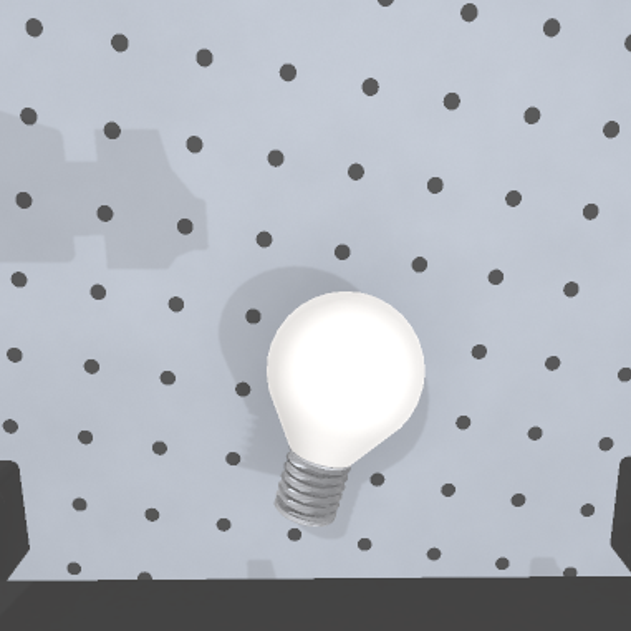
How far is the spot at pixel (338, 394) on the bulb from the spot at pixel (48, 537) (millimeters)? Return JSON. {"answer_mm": 164}
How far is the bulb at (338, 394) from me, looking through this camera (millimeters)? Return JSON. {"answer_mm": 228}
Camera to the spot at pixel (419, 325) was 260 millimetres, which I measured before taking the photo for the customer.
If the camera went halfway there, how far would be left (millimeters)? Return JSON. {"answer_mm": 130}
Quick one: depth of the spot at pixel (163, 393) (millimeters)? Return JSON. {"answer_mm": 265}
